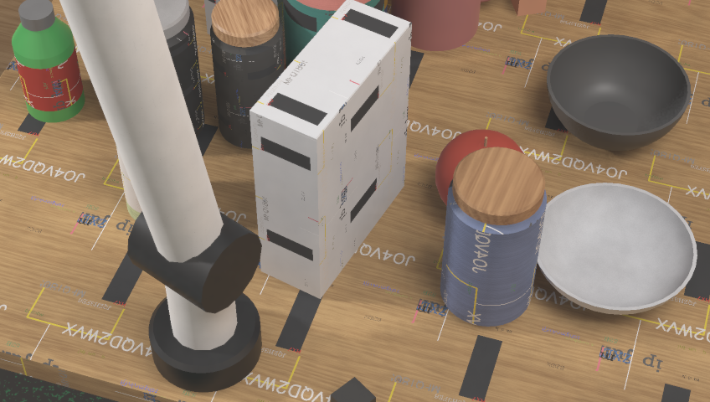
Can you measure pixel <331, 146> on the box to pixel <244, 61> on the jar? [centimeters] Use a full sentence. As the crow flies, pixel <331, 146> on the box to pixel <244, 61> on the jar is 17.5 cm.
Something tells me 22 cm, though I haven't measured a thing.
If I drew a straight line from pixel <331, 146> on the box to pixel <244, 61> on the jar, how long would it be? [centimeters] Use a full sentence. Measured point to point, pixel <331, 146> on the box and pixel <244, 61> on the jar are 17.5 cm apart.
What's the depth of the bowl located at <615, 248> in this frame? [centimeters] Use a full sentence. Seen from the camera, the bowl located at <615, 248> lies at a depth of 123.2 cm.
